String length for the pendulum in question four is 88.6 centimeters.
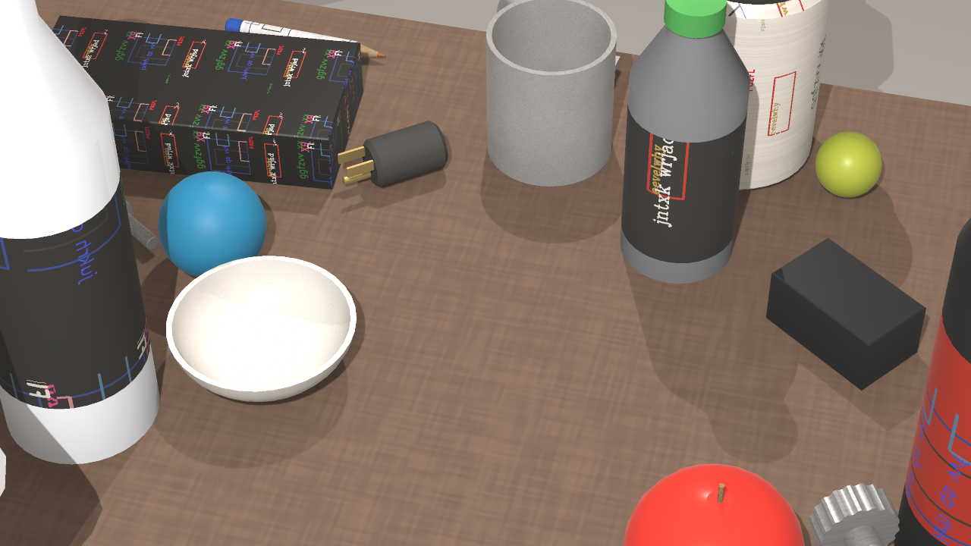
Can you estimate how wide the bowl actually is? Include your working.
Depth ~ 101.0 cm
Edges: (166, 328), (354, 328)
Apparent size = 354 - 166 = 188 px
Focal length ~ 2020 px
True size = depth * apparent size / focal length = 101.0 * 188 / 2020 = 9.4 cm
